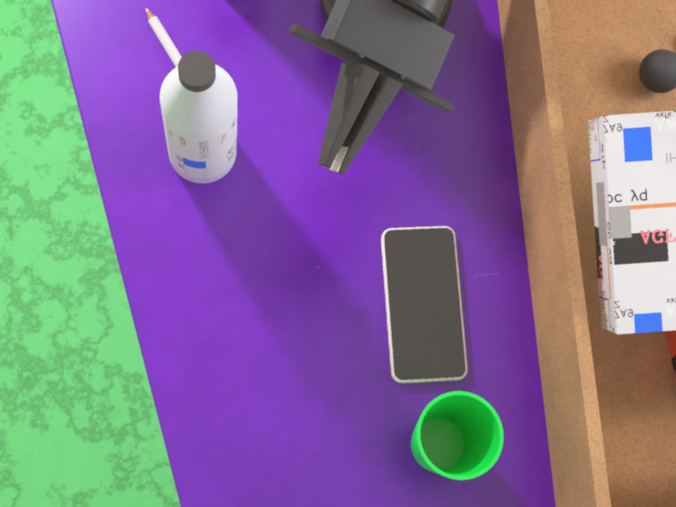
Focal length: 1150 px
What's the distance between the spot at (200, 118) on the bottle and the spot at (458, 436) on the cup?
About 374 millimeters.
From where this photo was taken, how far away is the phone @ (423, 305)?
About 1080 millimeters.
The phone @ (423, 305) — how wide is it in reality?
About 71 millimeters.
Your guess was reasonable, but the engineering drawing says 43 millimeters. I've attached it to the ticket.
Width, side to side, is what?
43 millimeters.
